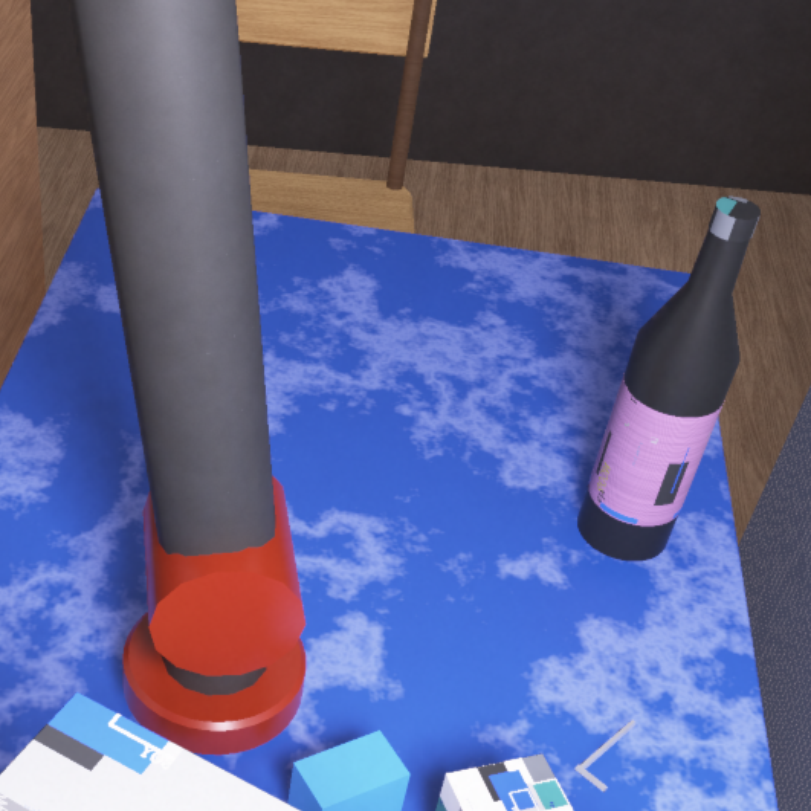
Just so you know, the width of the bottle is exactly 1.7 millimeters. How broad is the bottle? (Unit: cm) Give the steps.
1.7 millimeters can't be right, so I'll go by the picture.
Distance ≈ 97.6 cm
Edges: (628, 361), (726, 394)
Size in the image = √((726 - 628)² + (394 - 361)²) = 103 px
Focal length ≈ 1330 px
Physical size = distance × size in the image / focal length = 97.6 × 103 / 1330 = 7.6 cm
